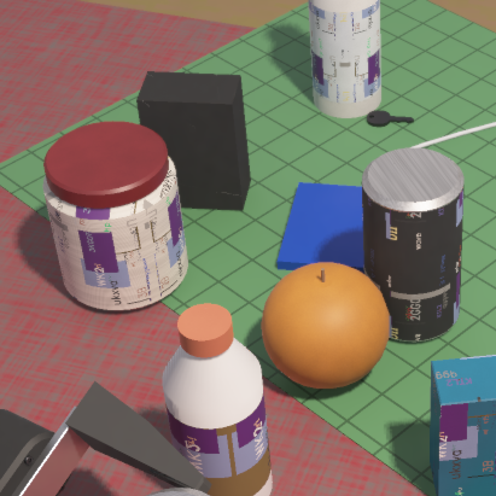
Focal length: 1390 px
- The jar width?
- 8.8 cm
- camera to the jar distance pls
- Depth: 91.8 cm.
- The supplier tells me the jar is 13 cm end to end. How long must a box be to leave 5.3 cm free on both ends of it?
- That comes to 23.6 cm.
